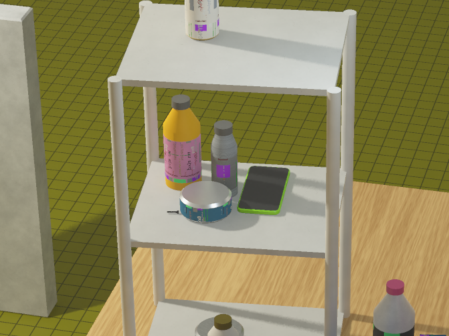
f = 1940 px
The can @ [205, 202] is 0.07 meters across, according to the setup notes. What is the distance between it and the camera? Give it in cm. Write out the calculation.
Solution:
True size ≈ 7.0 cm (given)
Opposite edges: (180, 202), (231, 202)
Size in pixels = 231 − 180 = 51 px
Depth = focal length × true size ÷ size in pixels = 1940 × 7.0 ÷ 51 = 266.3 cm
